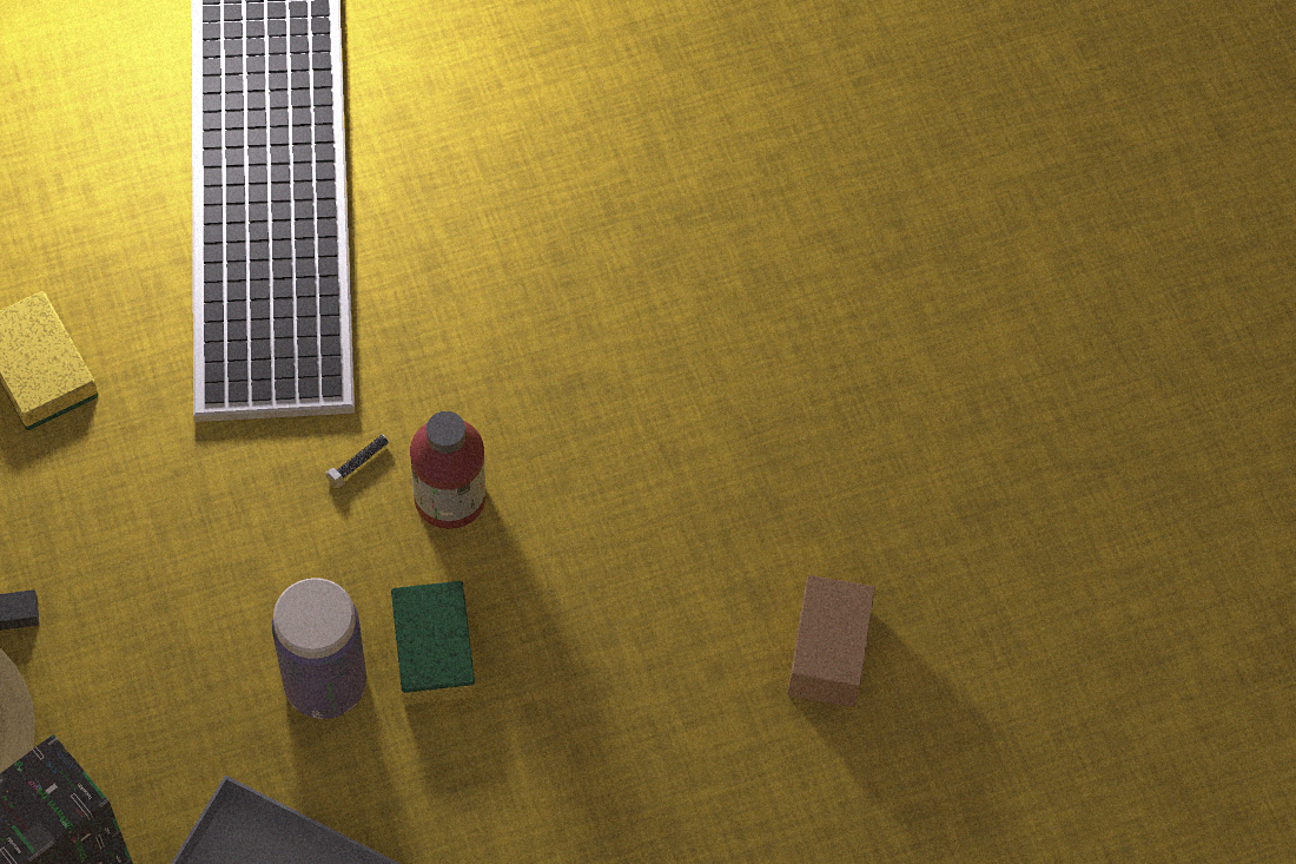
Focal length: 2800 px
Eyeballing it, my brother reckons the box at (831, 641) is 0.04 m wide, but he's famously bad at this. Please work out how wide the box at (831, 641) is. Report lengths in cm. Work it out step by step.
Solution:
Depth ≈ 213.7 cm
Edges: (796, 635), (865, 646)
Apparent span = √((865 - 796)² + (646 - 635)²) = 70 px
Actual span = depth × apparent span / focal length = 213.7 × 70 / 2800 = 5.3 cm
